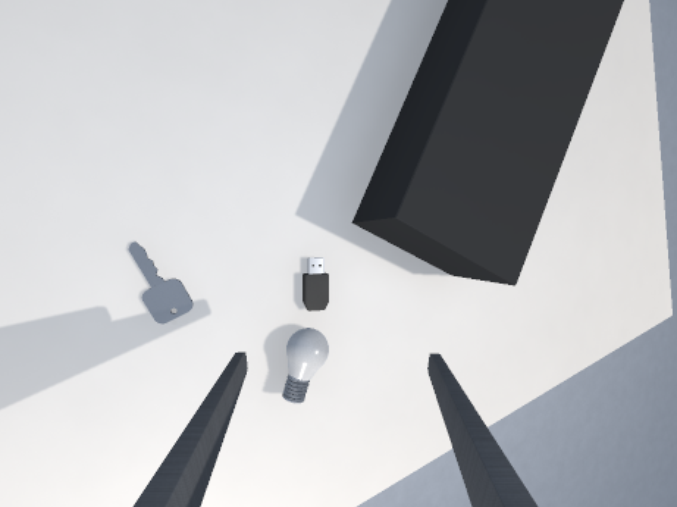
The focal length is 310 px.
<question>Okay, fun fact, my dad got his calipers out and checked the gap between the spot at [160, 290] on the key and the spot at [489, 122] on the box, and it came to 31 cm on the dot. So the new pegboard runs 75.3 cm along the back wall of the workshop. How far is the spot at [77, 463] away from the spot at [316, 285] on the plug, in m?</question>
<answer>0.24 m</answer>
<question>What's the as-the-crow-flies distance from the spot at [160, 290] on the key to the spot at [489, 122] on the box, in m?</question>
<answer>0.31 m</answer>
